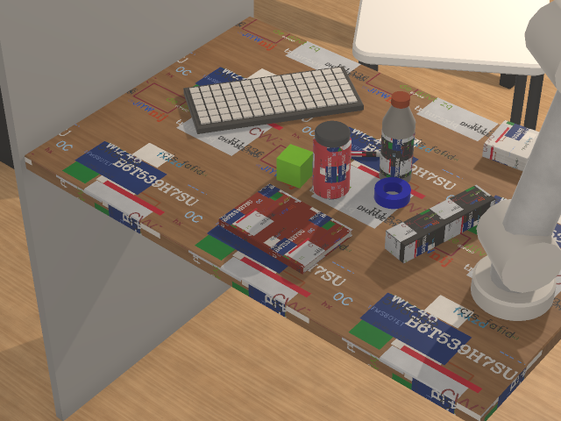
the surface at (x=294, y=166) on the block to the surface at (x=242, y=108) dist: 0.7 feet
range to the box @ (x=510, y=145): 7 feet
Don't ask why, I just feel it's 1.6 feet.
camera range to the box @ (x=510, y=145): 7 feet
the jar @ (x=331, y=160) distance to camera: 6.6 feet
